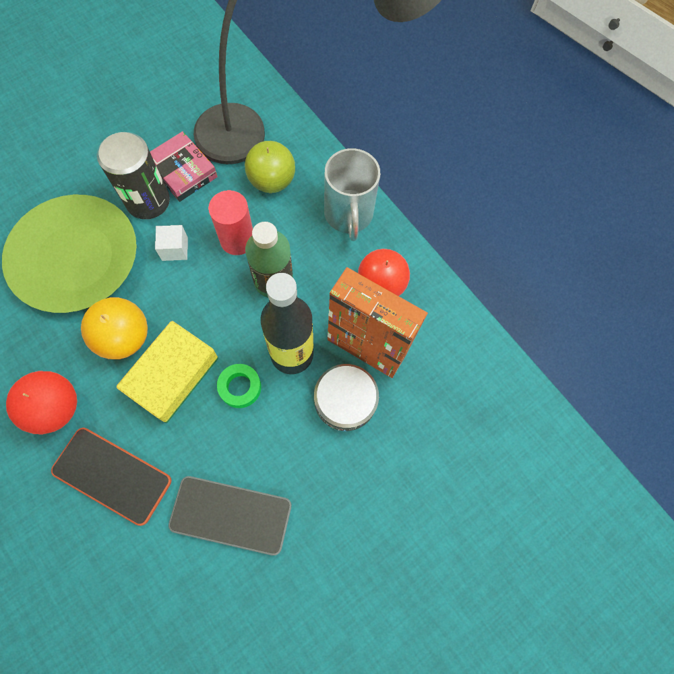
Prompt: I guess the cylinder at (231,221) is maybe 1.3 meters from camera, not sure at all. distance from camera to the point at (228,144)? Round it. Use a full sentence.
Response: The camera sees the point at (228,144) at a depth of 0.86 meters.

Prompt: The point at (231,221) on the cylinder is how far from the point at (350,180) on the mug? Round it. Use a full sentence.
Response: A straight line from the point at (350,180) on the mug to the point at (231,221) on the cylinder would be 0.2 meters long.

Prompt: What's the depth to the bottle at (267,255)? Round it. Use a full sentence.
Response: The z-distance from the camera to the bottle at (267,255) is 0.69 meters.

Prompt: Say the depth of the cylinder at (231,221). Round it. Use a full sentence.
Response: The depth of the cylinder at (231,221) is 0.73 meters.

